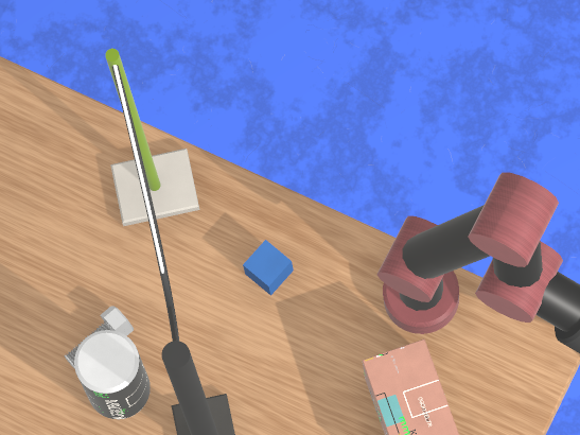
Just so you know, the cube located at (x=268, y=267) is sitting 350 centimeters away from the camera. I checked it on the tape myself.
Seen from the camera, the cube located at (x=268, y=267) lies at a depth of 350 centimeters.
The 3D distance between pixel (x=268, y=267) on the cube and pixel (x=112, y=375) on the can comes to 22 centimeters.
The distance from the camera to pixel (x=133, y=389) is 342 centimeters.
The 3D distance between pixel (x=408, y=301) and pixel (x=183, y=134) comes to 101 centimeters.
